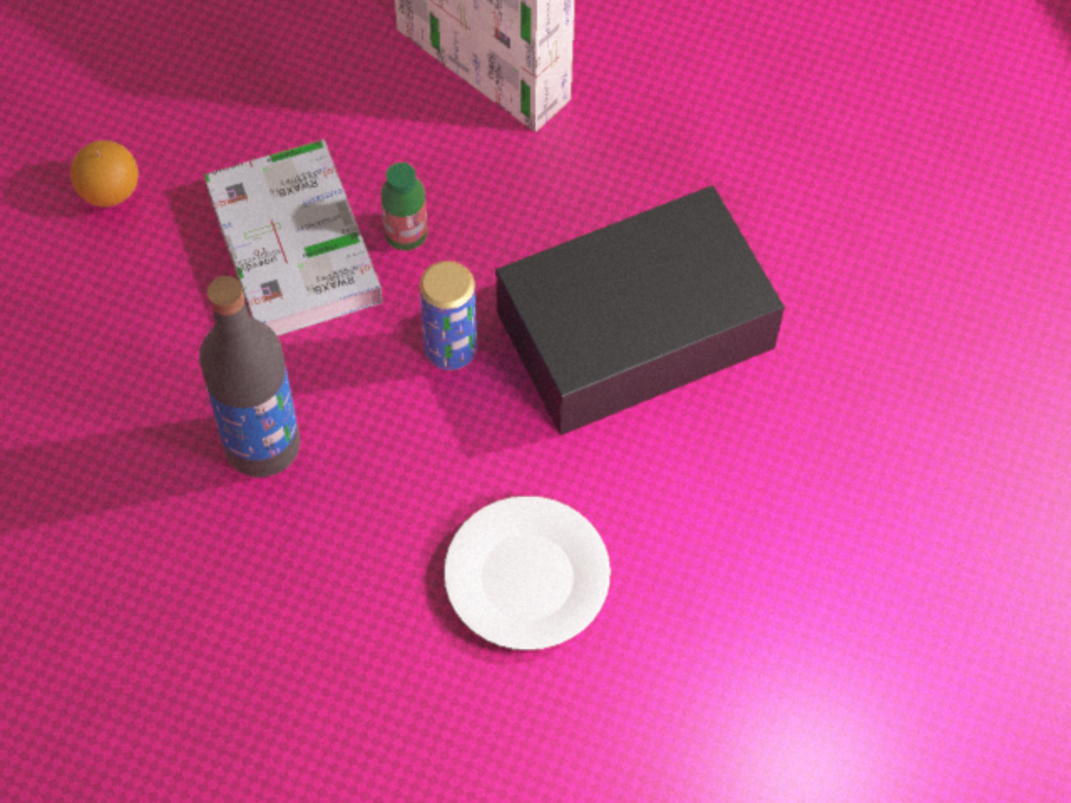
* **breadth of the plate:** 16 centimetres
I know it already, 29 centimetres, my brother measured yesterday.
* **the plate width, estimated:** 29 centimetres
